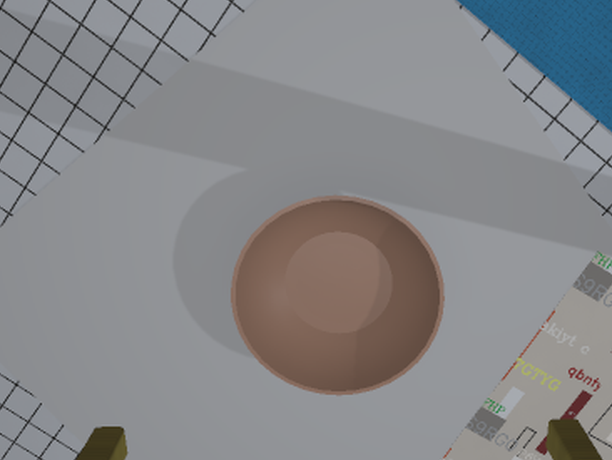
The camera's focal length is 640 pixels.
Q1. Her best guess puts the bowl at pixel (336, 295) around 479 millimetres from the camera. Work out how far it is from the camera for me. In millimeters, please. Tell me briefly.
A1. Close to 460 millimetres.

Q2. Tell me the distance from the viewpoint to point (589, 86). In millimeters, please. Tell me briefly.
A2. Looks like 1103 millimetres.

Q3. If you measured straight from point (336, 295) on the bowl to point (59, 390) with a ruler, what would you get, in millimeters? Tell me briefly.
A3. About 231 millimetres.

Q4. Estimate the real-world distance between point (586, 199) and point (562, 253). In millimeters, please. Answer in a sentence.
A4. That's roughly 40 millimetres.

